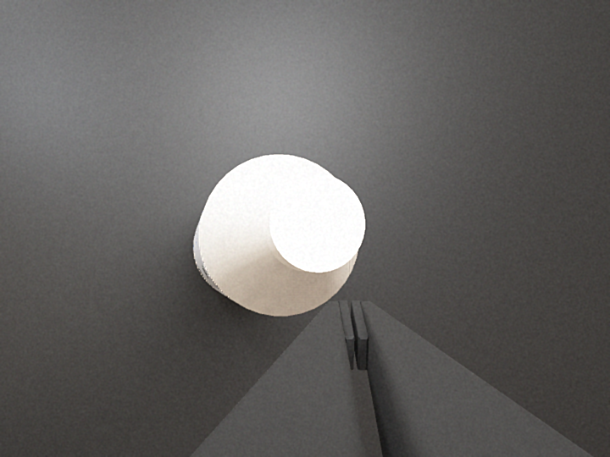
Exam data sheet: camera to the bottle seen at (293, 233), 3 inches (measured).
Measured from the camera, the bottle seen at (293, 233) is 3 inches away.
